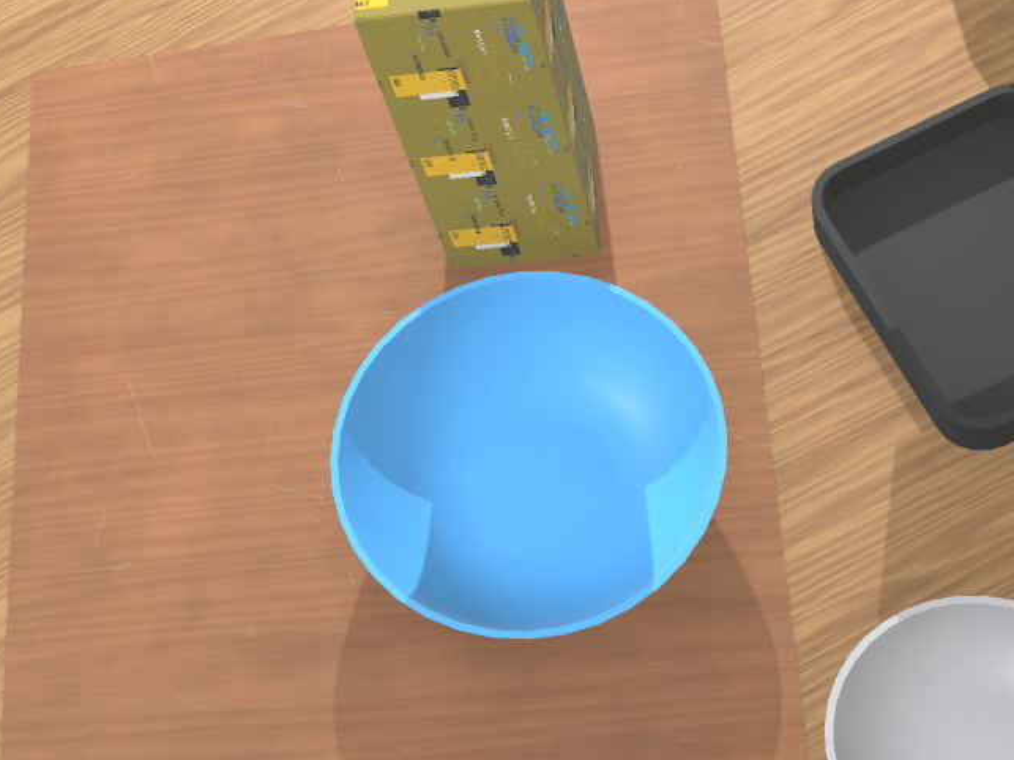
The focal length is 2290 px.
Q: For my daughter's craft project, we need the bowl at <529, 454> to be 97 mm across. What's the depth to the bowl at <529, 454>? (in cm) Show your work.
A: Actual size ~ 15.6 cm
Endpoints: (331, 454), (726, 454)
Size in the image = 726 - 331 = 395 px
Depth = focal length * actual size / size in the image = 2290 * 15.6 / 395 = 90.4 cm
